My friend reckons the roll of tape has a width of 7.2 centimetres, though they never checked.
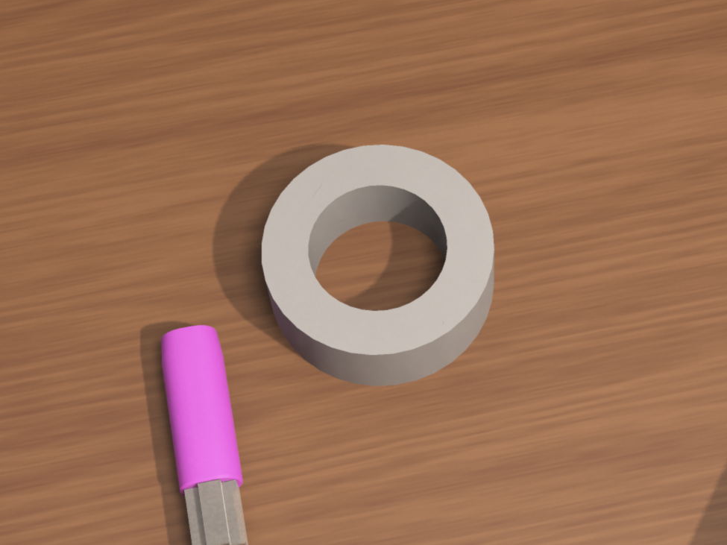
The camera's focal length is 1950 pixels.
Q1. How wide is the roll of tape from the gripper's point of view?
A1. 5.3 centimetres.

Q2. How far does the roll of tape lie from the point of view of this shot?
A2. 46 centimetres.

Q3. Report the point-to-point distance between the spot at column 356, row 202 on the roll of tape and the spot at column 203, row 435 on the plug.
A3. 6.7 centimetres.

